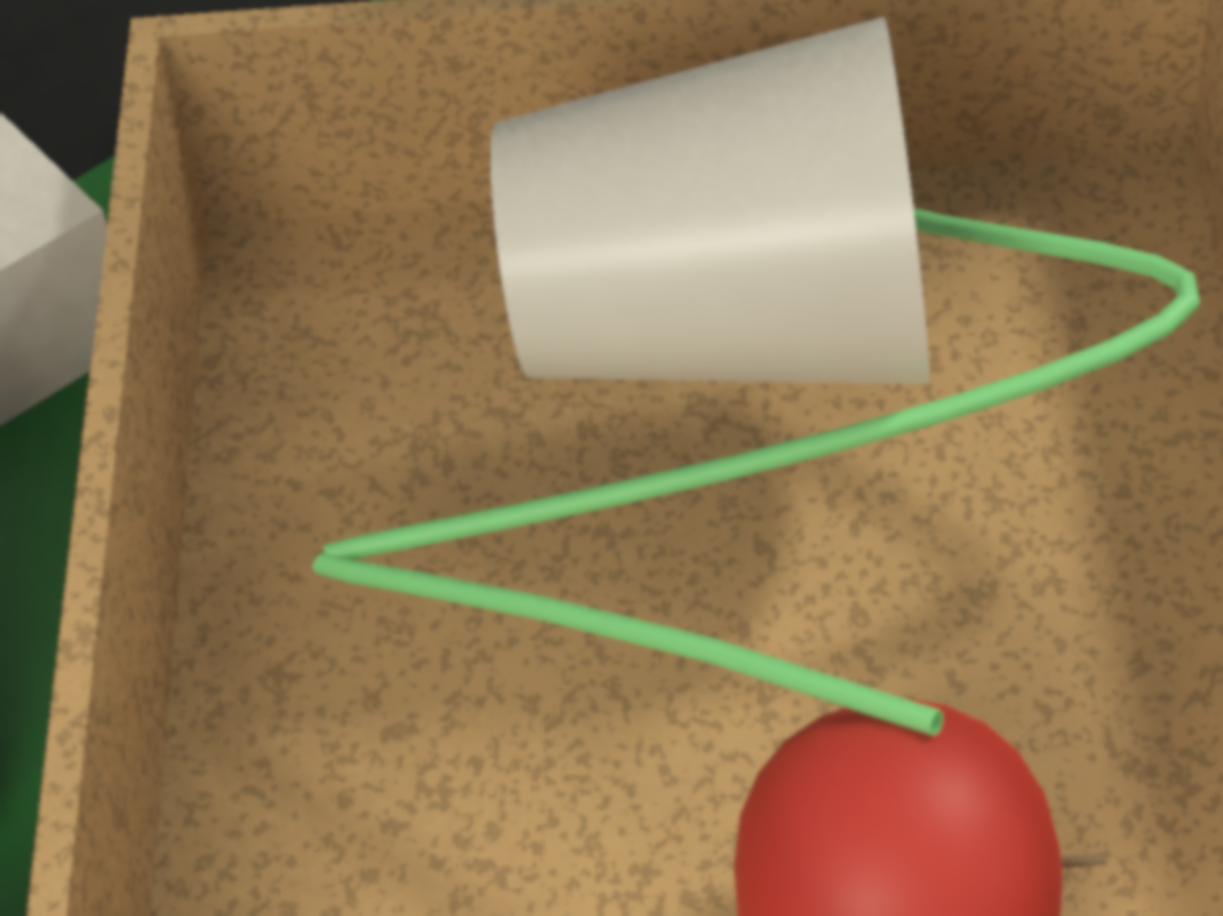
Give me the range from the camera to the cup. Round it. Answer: Around 25 in
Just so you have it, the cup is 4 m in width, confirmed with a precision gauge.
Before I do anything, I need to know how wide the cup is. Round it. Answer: Roughly 4 in. The 4 m figure must have the wrong number or unit.
